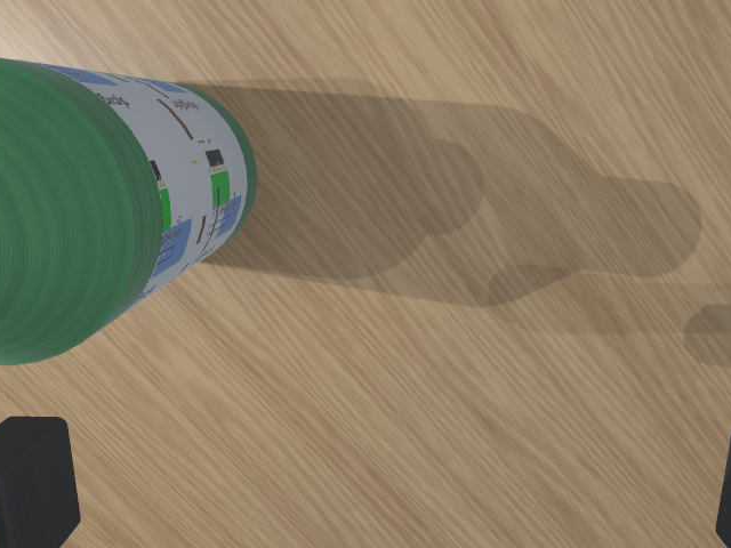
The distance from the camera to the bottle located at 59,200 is 118 millimeters.
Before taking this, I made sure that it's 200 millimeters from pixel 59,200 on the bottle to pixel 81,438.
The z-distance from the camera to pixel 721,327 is 255 millimeters.
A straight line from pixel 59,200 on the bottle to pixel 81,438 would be 200 millimeters long.
